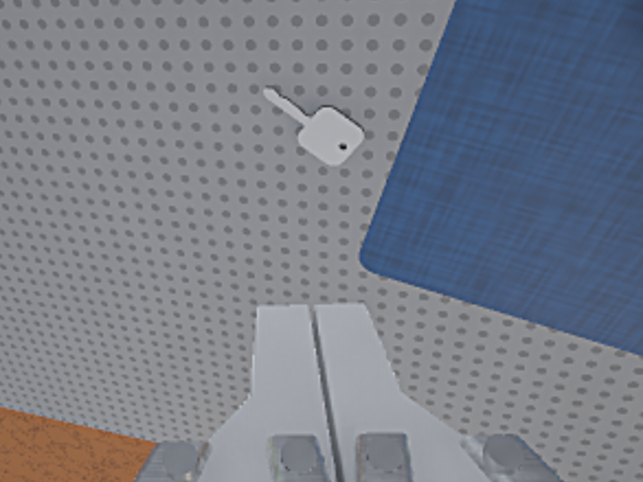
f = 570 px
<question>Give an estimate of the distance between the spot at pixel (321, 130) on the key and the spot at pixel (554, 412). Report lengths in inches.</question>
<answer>9.4 in</answer>
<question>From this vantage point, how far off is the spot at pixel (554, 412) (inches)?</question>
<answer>15.6 in</answer>
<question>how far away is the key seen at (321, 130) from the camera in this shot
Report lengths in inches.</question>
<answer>11.5 in</answer>
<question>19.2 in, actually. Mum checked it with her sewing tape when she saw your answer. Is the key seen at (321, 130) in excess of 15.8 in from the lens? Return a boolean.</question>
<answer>True</answer>
